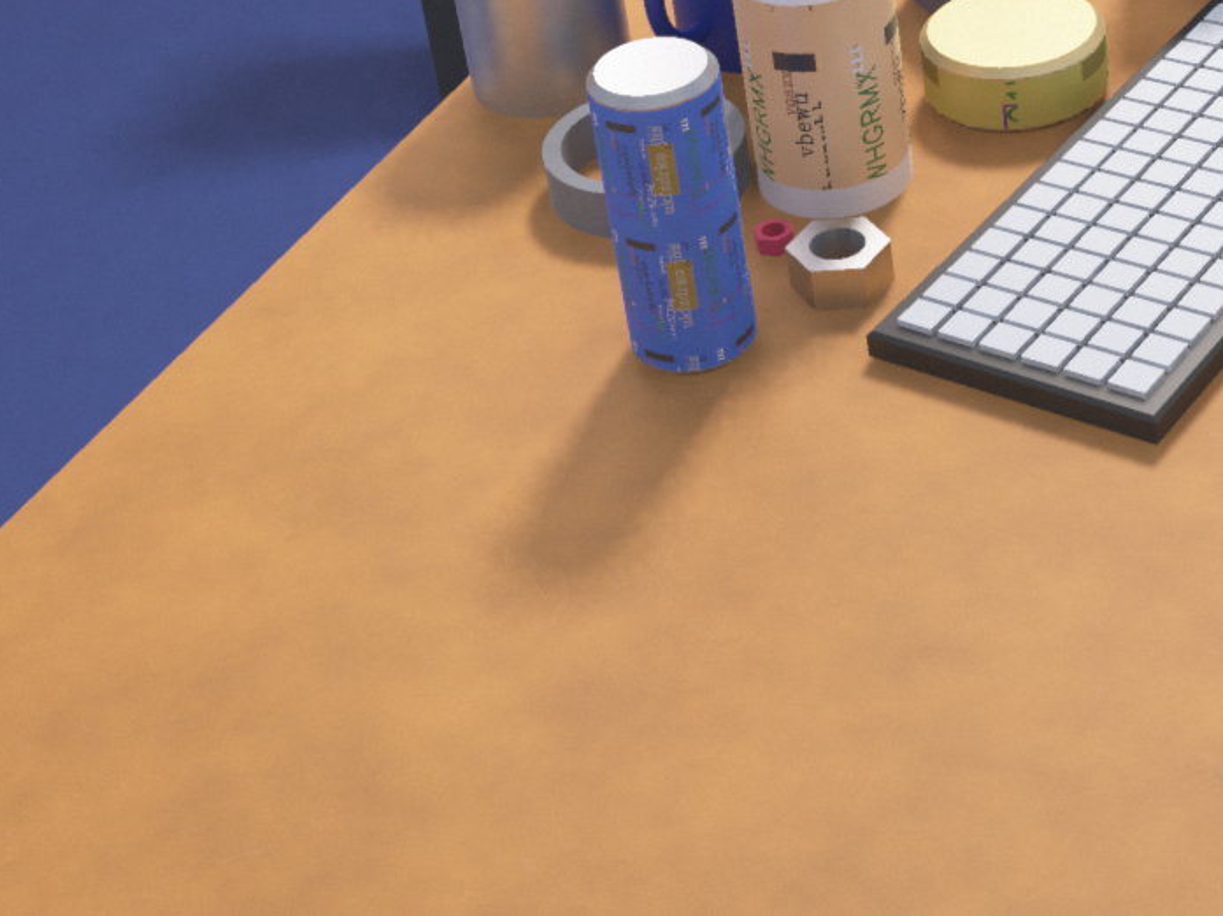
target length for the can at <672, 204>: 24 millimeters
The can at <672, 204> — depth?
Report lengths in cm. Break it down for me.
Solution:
Real span ~ 14.0 cm
Opposite edges: (646, 39), (701, 373)
Apparent span = sqrt((701 - 646)**2 + (373 - 39)**2) = 338 px
Focal length ~ 2740 px
Depth = focal length * real span / apparent span = 2740 * 14.0 / 338 = 113.5 cm
